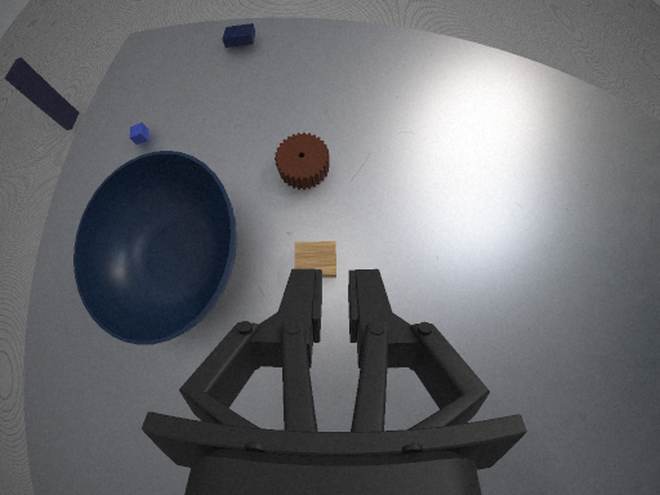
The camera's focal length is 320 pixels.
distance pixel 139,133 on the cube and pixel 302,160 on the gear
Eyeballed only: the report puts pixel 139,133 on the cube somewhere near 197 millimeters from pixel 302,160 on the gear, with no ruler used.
188 millimeters

